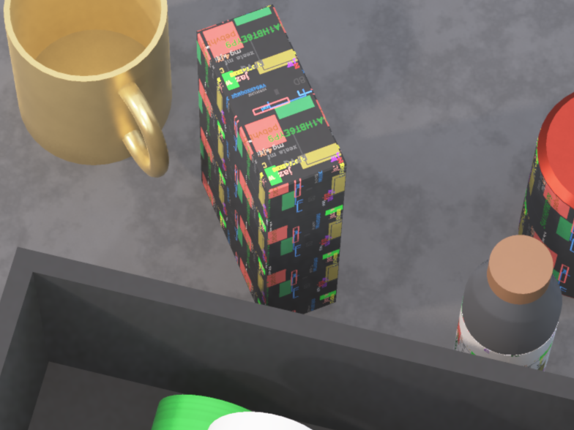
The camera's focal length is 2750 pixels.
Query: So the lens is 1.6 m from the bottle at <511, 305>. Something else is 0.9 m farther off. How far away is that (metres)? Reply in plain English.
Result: That comes to 2.5 m.
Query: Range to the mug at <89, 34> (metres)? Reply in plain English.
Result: Depth: 1.8 m.
